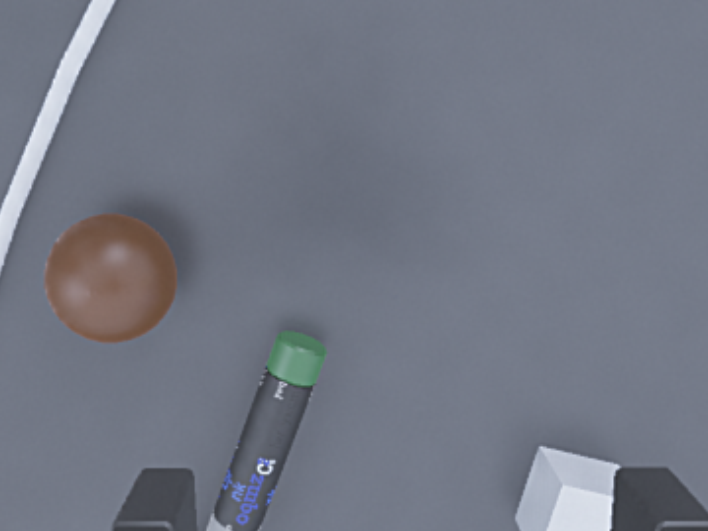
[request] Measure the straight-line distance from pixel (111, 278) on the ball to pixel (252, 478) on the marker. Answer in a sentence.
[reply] Going straight from pixel (111, 278) on the ball to pixel (252, 478) on the marker covers 3.6 inches.
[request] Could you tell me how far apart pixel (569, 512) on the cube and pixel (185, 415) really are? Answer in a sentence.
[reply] The straight-line distance between pixel (569, 512) on the cube and pixel (185, 415) is 5.5 inches.
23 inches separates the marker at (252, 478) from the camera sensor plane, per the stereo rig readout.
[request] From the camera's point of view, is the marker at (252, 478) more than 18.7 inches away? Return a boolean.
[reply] True
